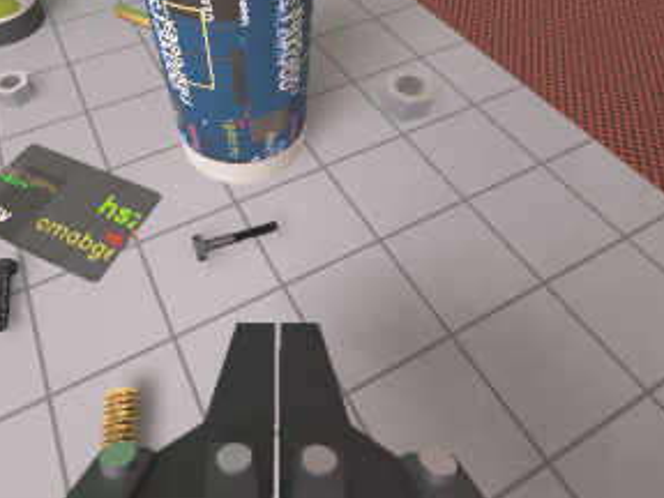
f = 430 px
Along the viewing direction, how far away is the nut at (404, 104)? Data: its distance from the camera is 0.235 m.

0.235 m.

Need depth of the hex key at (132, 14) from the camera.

0.264 m.

